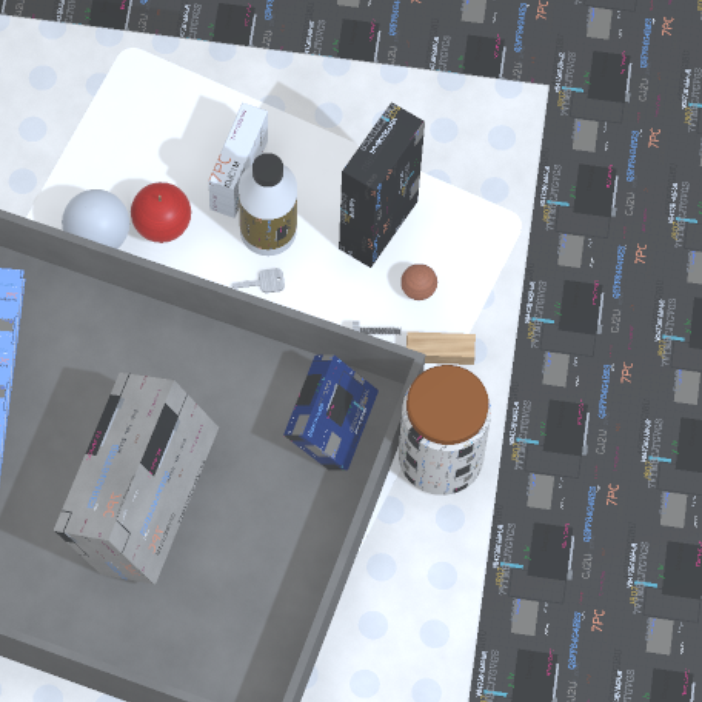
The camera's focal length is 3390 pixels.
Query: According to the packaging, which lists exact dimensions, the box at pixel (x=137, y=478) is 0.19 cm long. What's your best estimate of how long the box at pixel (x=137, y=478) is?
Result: Roughly 0.19 meters. The 0.19 cm figure must have the wrong number or unit.
